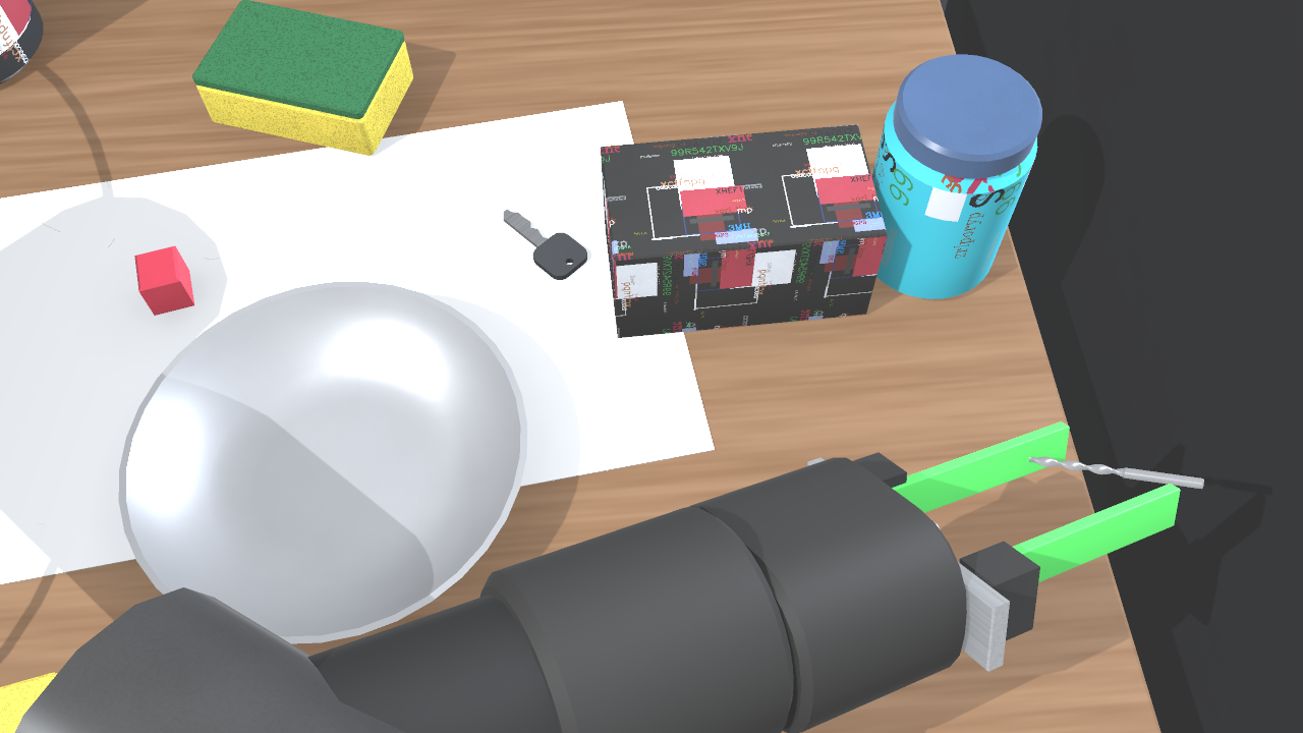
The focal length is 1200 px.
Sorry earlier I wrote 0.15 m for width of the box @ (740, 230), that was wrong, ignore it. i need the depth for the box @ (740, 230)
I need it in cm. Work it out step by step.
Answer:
Physical size: about 12.3 cm
Endpoints: (607, 242), (882, 216)
Apparent size = sqrt((882 - 607)^2 + (242 - 216)^2) = 276 px
Depth = focal length * physical size / apparent size = 1200 * 12.3 / 276 = 53.5 cm
